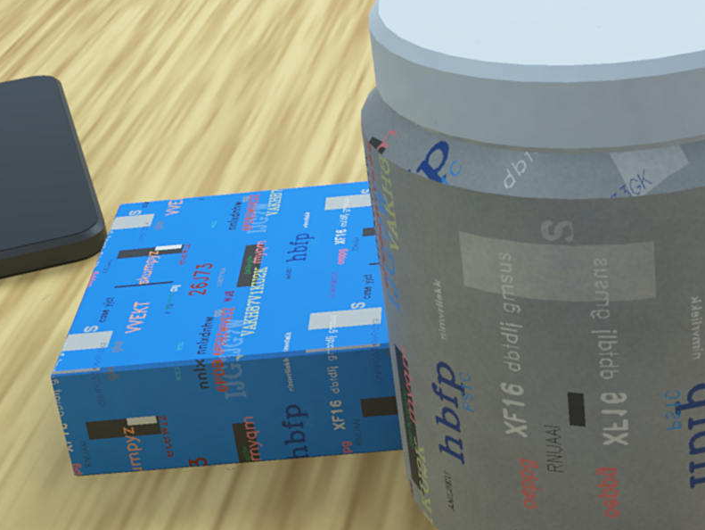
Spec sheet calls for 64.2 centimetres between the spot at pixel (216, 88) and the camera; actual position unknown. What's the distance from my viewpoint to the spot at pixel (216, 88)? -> around 54.9 centimetres
